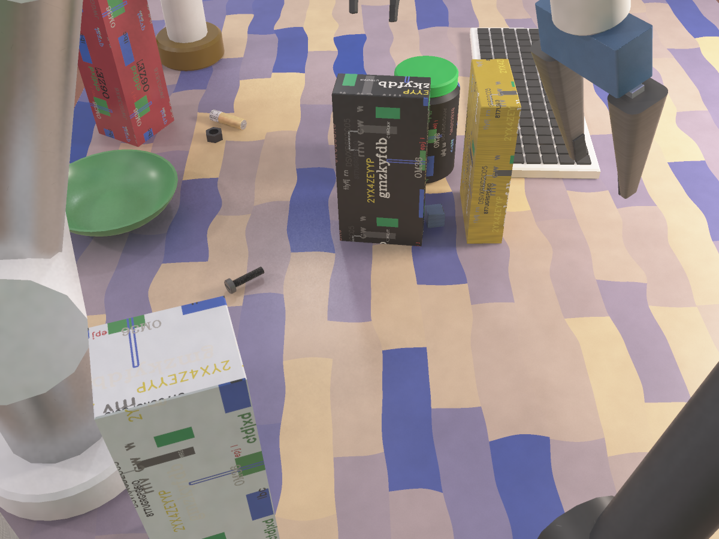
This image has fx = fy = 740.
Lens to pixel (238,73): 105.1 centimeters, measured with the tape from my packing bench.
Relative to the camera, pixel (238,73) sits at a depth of 105.1 centimeters.
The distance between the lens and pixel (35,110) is 38.3 centimeters.
